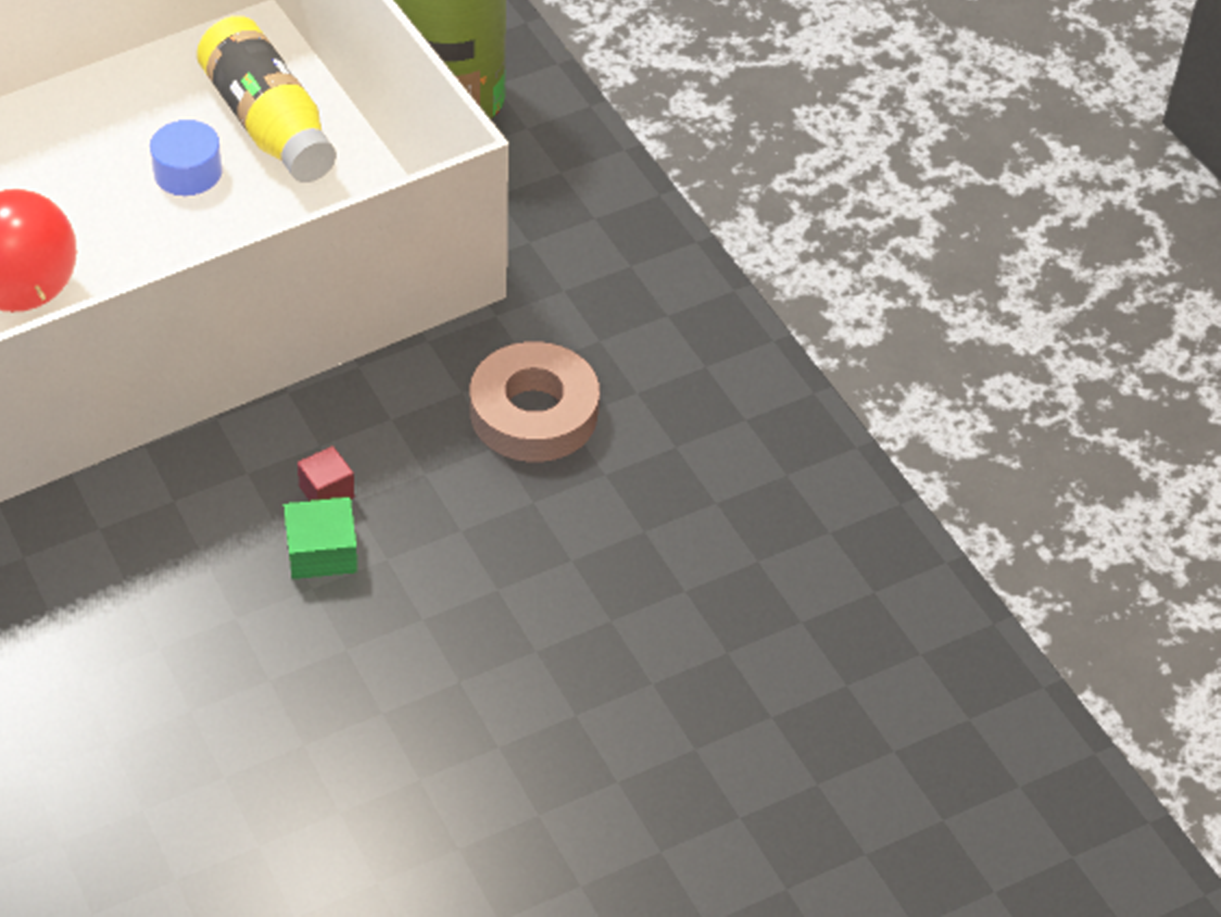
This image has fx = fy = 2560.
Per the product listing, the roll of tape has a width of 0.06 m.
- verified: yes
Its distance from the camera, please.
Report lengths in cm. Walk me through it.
Actual span: about 6.0 cm (given)
Edges: (470, 400), (598, 400)
Span in the image = 598 - 470 = 128 px
Depth = focal length * actual span / span in the image = 2560 * 6.0 / 128 = 120.0 cm
